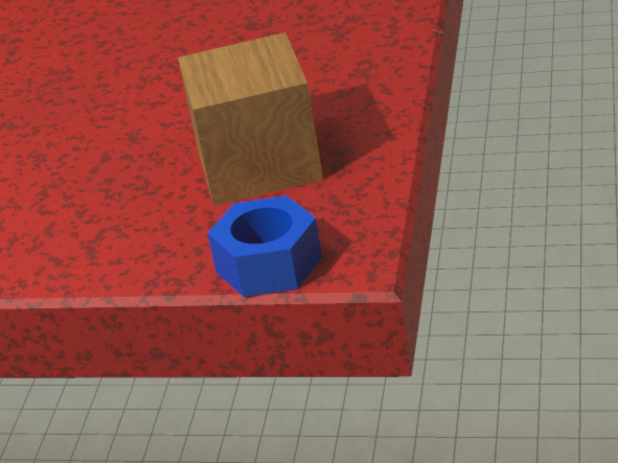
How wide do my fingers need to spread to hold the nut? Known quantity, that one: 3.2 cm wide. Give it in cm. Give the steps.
Actual size ≈ 3.2 cm (given)
No estimate is needed, so the answer is 3.2 cm.
